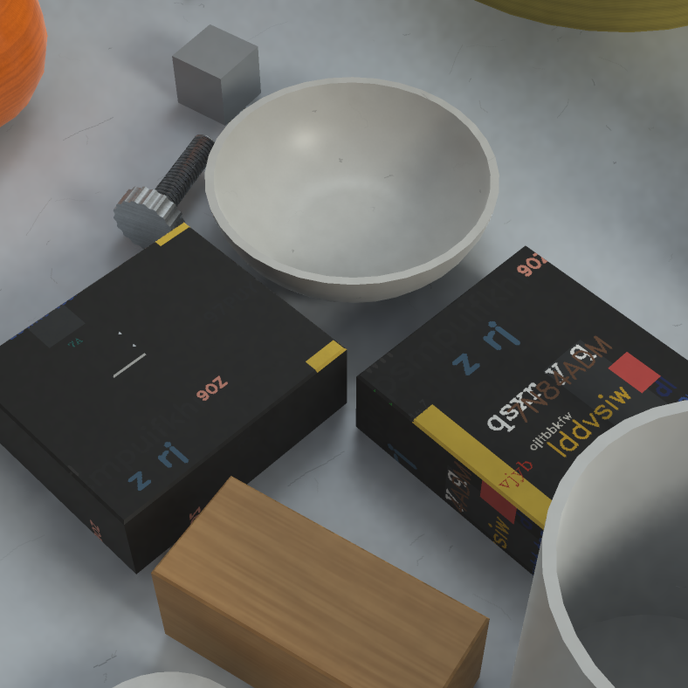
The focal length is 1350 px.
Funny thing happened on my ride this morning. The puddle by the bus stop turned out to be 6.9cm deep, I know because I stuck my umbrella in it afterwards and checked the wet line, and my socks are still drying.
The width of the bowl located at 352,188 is 9.8cm.
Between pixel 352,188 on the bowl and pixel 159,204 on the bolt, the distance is 7.3cm.
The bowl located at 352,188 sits 49.3cm from the camera.
